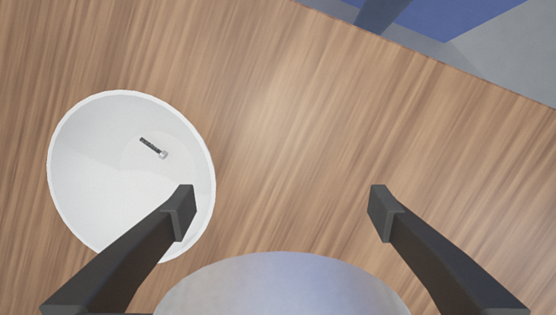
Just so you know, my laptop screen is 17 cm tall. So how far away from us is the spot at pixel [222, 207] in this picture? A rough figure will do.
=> 23 cm.
